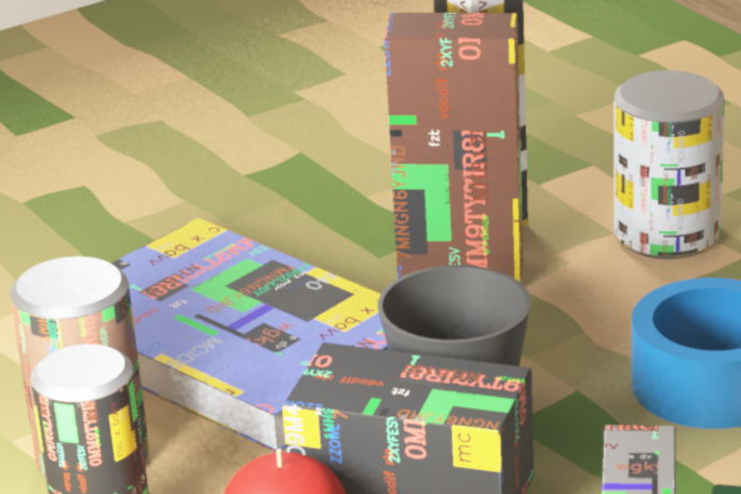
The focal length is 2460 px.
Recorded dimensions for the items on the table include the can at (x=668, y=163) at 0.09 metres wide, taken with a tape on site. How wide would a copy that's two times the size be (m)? 0.18 metres.
